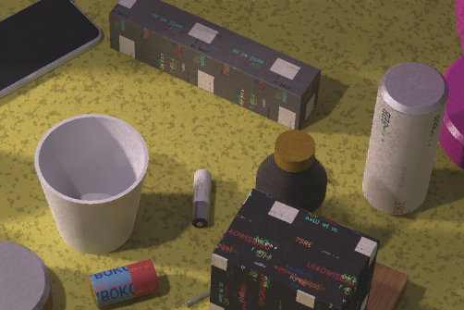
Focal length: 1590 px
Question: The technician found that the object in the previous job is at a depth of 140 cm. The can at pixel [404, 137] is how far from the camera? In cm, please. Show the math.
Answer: True span ≈ 5.2 cm
Opposite edges: (370, 131), (436, 144)
Apparent span = √((436 - 370)² + (144 - 131)²) = 67 px
Distance from the camera = focal length × true span / apparent span = 1590 × 5.2 / 67 = 123.4 cm
